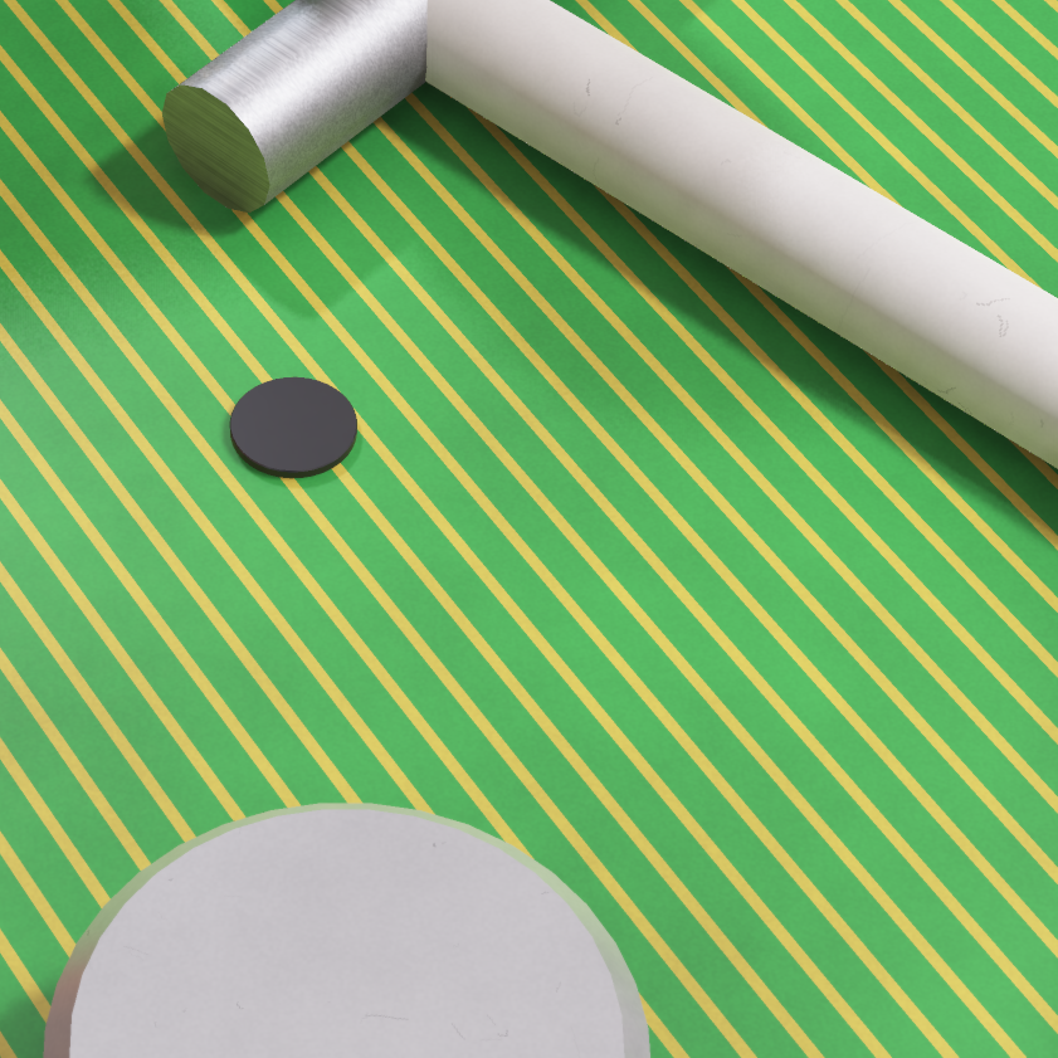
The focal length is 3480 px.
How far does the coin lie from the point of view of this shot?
60.1 centimetres.
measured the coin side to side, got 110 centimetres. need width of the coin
I think there's been a mix-up: it looks like 2.2 centimetres, not 110 centimetres.
